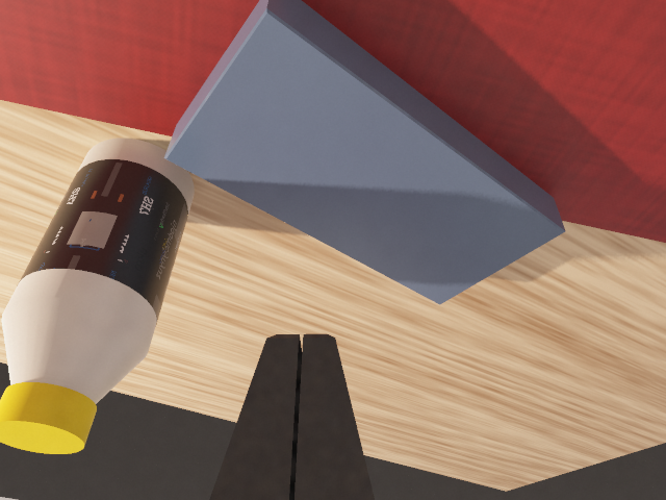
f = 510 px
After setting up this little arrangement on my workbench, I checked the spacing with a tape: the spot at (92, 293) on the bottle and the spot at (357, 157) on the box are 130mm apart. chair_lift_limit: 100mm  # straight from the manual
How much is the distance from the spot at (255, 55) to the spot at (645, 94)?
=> 183mm
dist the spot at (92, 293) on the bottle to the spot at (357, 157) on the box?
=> 130mm
